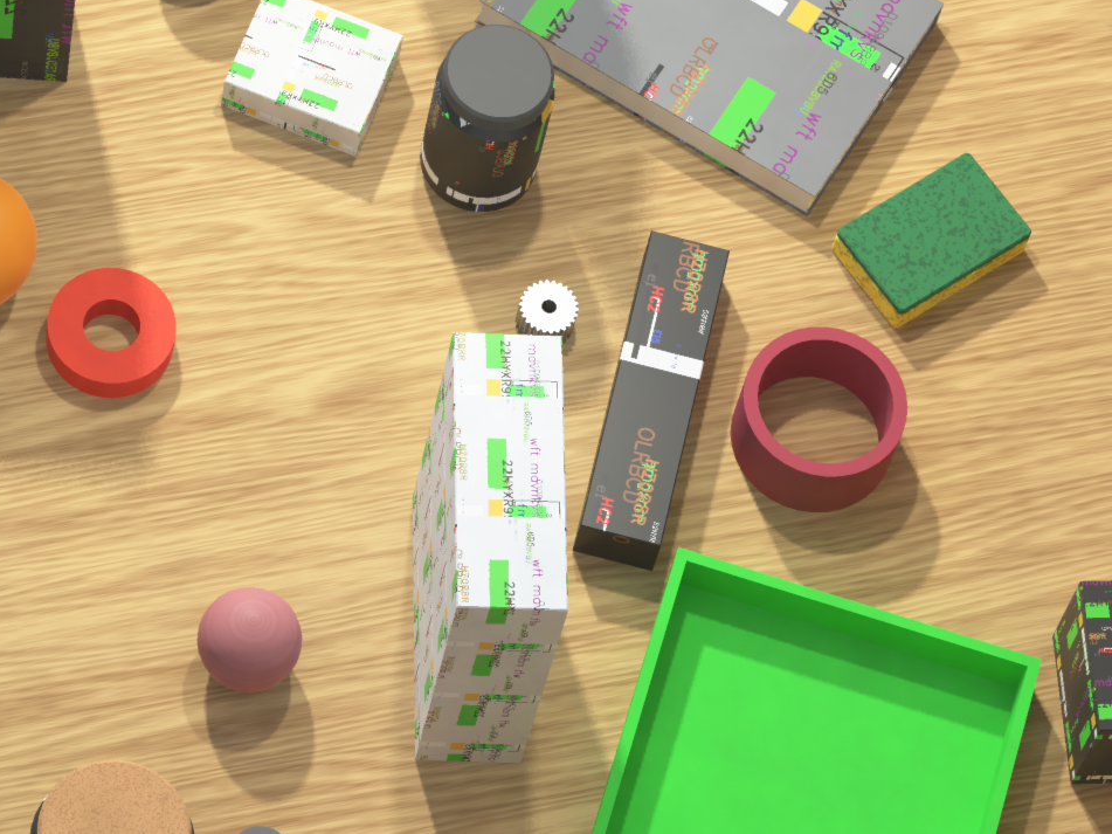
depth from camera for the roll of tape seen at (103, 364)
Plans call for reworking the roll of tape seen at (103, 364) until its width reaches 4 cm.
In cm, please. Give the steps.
Actual span ≈ 7.1 cm
Opposite edges: (46, 332), (174, 332)
Span in pixels = 174 − 46 = 128 px
Focal length ≈ 5900 px
Depth = focal length × actual span ÷ span in pixels = 5900 × 7.1 ÷ 128 = 327.3 cm
